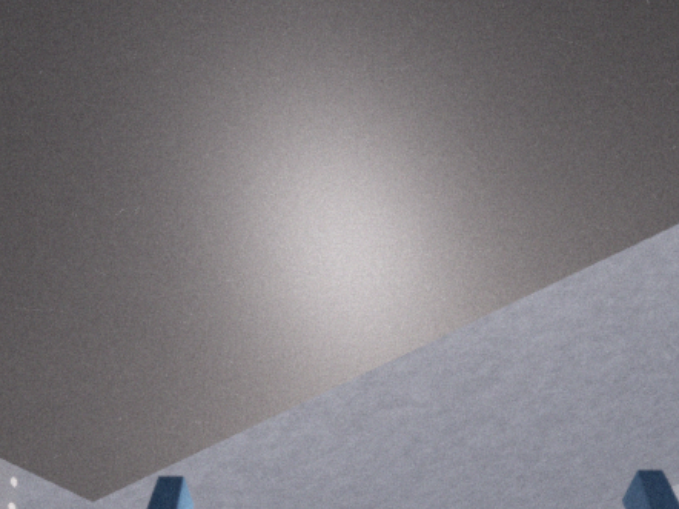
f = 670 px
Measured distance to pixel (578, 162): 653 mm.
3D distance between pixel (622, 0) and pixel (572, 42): 50 mm
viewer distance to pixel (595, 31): 545 mm
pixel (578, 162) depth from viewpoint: 653 mm
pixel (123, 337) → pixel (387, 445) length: 2912 mm
